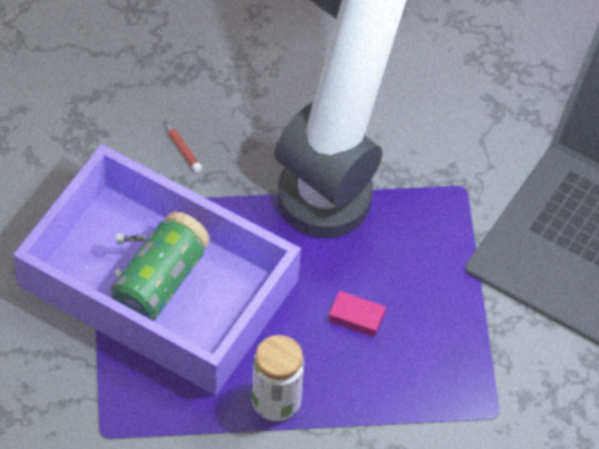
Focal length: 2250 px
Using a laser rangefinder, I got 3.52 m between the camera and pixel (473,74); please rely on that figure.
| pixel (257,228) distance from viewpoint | 3.25 m. |
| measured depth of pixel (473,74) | 3.52 m. |
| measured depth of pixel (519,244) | 3.33 m. |
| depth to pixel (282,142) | 3.25 m. |
